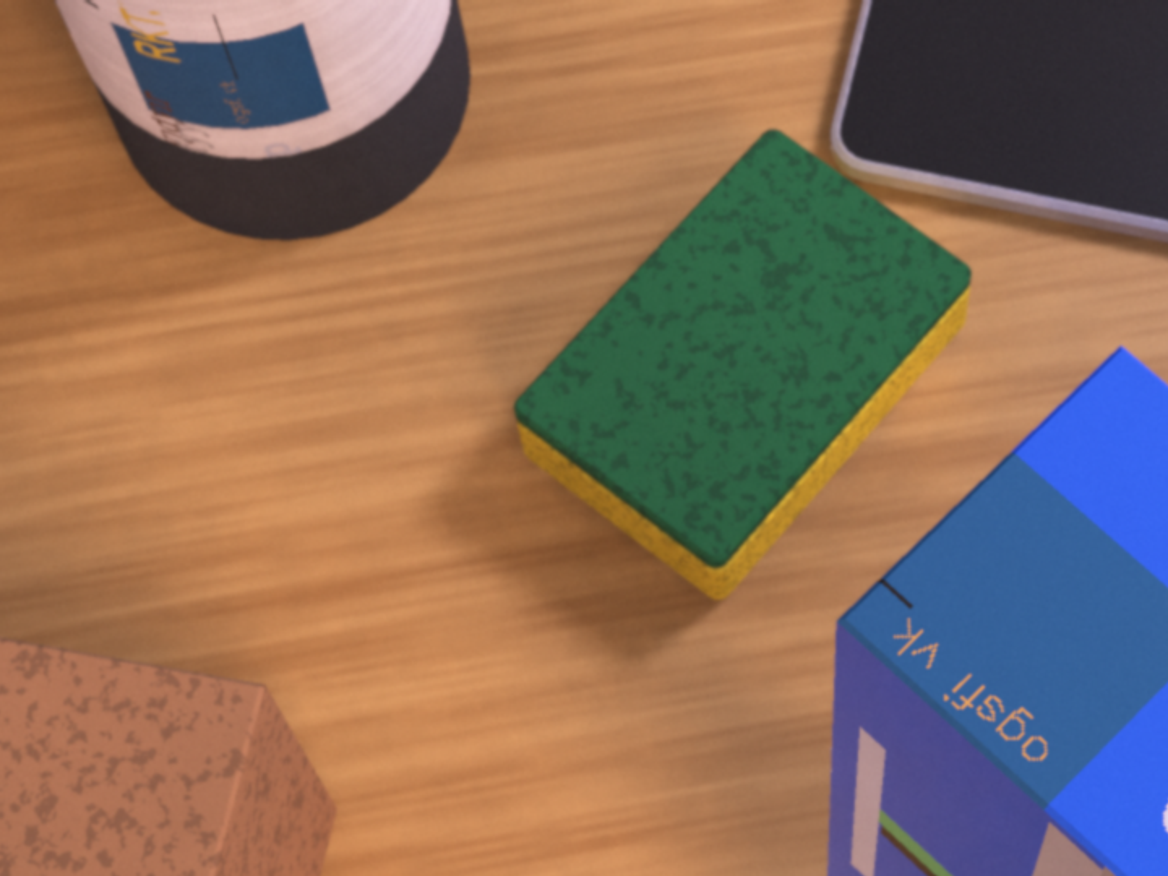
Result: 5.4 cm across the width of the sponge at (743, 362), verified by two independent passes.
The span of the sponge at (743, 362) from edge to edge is 5.4 cm.
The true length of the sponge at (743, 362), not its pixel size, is 8.1 cm.
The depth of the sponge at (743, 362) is 51.7 cm.
